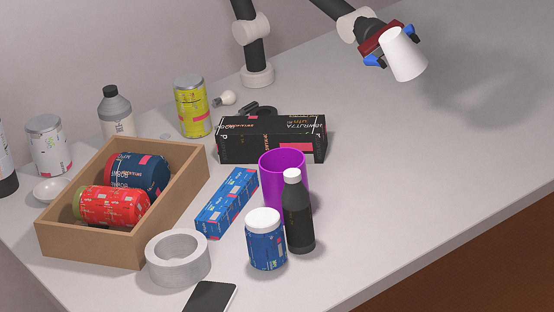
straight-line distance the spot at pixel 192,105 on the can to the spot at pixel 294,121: 0.22 meters
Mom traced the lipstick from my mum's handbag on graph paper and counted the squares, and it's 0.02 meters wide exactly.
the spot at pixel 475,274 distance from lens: 2.82 meters
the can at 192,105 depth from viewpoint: 2.25 meters
